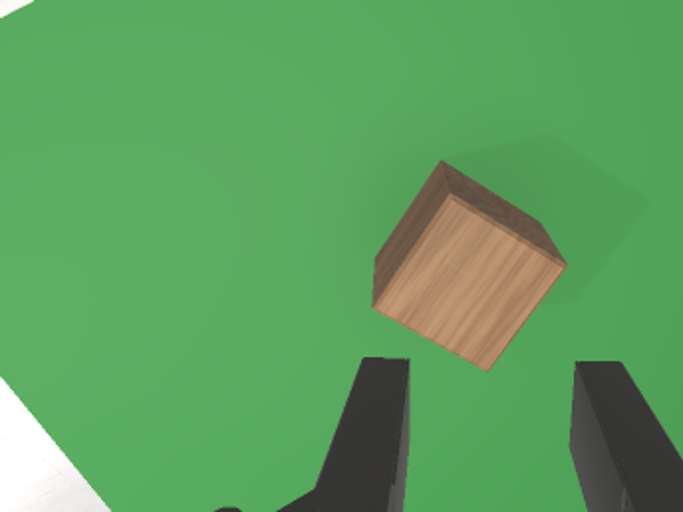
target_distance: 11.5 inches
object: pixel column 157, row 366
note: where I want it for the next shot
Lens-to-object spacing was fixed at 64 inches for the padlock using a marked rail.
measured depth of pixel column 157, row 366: 11.4 inches.
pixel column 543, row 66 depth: 9.2 inches.
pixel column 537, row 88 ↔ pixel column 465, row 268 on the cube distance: 3 inches.
